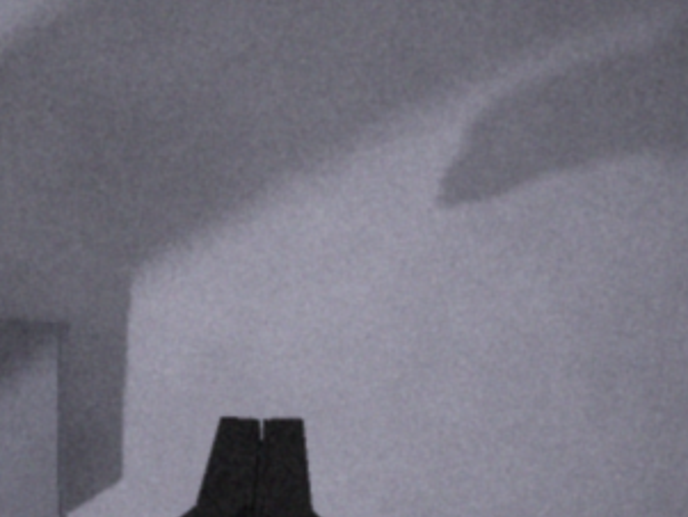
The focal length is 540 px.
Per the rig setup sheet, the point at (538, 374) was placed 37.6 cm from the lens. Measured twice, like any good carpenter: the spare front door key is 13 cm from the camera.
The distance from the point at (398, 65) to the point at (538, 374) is 23.8 cm.
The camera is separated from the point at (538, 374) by 37.6 cm.
